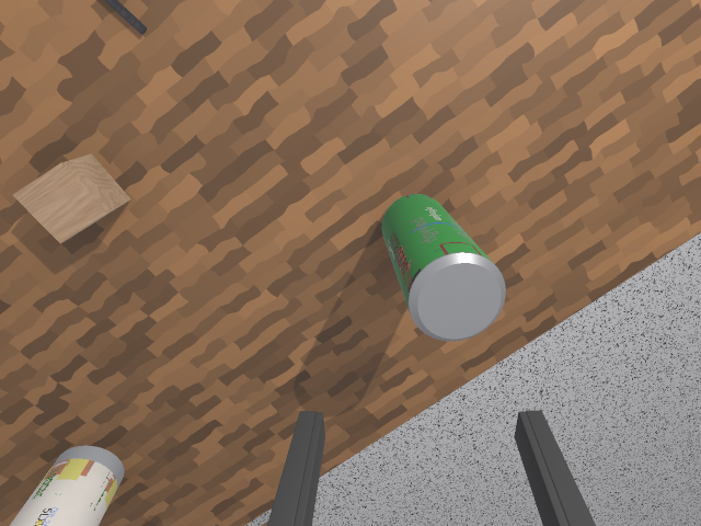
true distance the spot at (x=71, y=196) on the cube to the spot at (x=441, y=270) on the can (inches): 9.4
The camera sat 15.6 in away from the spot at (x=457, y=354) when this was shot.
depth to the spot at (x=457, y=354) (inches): 15.6
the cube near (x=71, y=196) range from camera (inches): 11.3
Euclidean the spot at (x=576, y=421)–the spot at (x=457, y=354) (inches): 49.6
